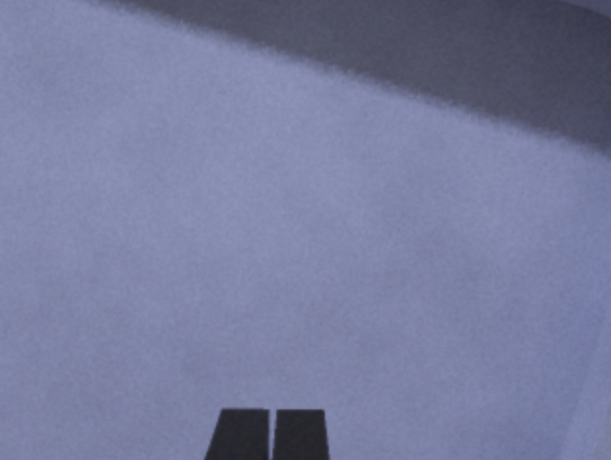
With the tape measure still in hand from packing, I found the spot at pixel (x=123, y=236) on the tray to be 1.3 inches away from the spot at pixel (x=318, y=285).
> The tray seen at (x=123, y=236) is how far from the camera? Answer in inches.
6.7 inches
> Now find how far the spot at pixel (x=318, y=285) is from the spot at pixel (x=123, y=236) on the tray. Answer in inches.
1.3 inches
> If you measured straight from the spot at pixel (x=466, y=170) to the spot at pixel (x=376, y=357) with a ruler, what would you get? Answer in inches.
1.3 inches
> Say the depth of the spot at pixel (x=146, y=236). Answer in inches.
6.7 inches
